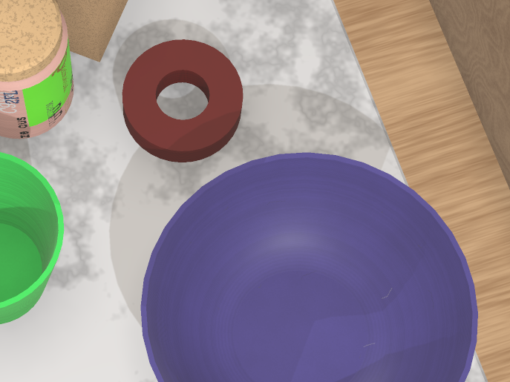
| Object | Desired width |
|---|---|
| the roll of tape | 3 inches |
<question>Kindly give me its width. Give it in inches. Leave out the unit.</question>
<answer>2.8</answer>
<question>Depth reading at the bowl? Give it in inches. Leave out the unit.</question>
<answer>36.7</answer>
